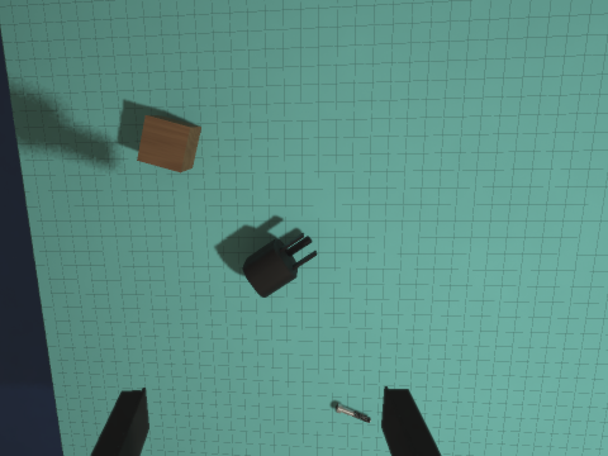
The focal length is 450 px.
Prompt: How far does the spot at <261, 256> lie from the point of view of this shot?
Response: 25.1 centimetres.

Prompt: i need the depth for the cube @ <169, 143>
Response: 23.9 centimetres.

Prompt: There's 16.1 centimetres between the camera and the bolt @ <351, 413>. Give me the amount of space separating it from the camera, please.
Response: 16.1 centimetres.

